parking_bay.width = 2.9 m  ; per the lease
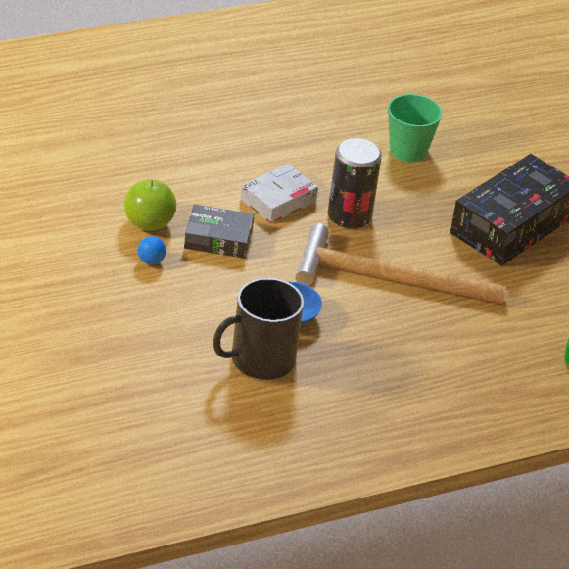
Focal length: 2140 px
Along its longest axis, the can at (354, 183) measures 0.13 m.
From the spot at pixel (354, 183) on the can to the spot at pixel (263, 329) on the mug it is 0.35 m.
